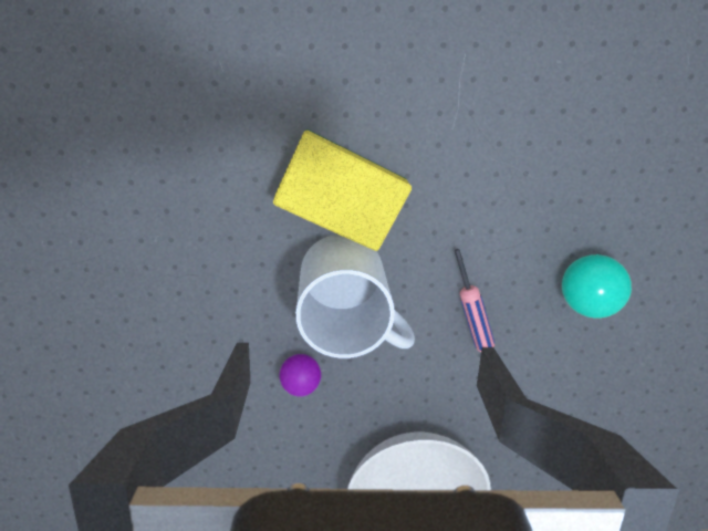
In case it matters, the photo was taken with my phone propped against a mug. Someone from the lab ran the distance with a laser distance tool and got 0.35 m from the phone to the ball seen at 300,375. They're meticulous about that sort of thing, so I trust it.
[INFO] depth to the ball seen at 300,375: 0.35 m.
